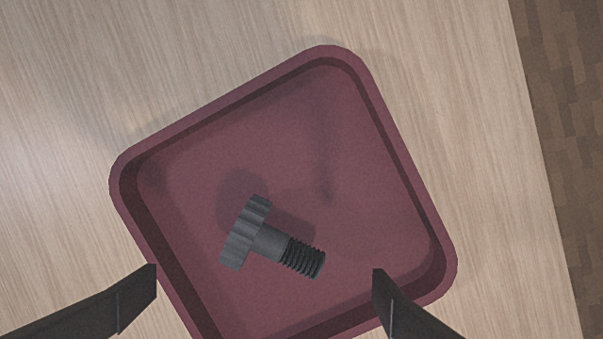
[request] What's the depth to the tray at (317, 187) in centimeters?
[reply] 19.1 centimeters.
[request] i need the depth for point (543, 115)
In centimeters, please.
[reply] 103.1 centimeters.
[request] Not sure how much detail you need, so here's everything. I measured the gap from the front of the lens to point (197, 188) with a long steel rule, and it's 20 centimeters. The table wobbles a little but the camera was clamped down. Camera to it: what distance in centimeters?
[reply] 20 centimeters.
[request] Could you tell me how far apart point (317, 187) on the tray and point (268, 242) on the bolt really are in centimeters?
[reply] 5.4 centimeters.
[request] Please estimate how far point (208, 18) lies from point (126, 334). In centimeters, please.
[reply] 25.9 centimeters.
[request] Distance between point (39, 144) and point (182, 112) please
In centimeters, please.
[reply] 11.6 centimeters.
